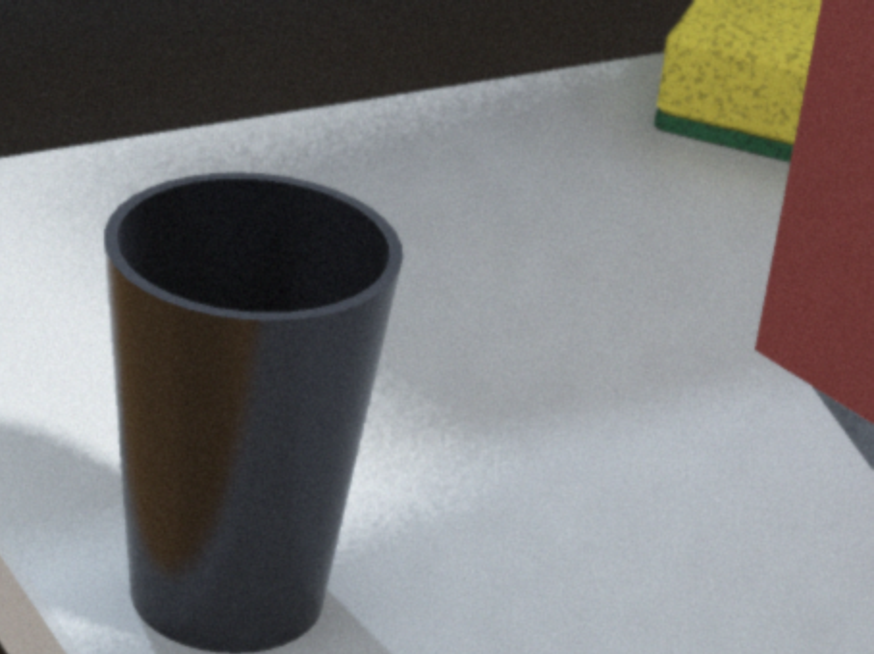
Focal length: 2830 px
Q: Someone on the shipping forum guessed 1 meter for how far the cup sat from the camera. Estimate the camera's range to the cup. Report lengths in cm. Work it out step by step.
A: Physical size: about 5.5 cm
Opposite edges: (118, 413), (366, 413)
Size in the image = 366 - 118 = 248 px
Distance = focal length * physical size / size in the image = 2830 * 5.5 / 248 = 62.8 cm
